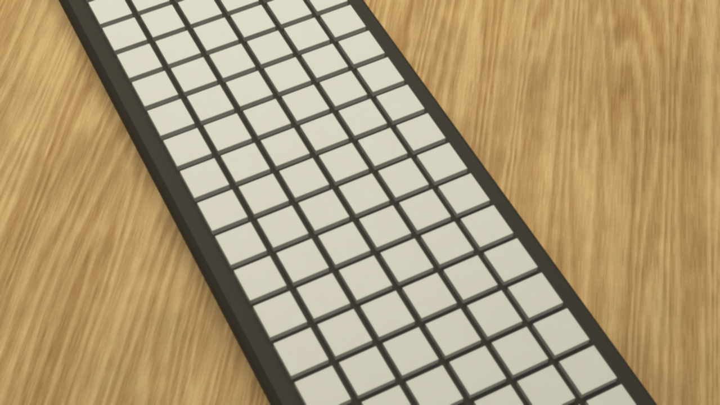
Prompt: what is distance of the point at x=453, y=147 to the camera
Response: 54.9 centimetres

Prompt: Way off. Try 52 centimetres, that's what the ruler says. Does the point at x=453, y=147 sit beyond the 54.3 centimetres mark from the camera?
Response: Nope

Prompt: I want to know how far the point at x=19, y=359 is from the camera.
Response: 47.3 centimetres

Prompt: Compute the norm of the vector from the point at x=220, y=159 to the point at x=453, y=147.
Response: 9.7 centimetres

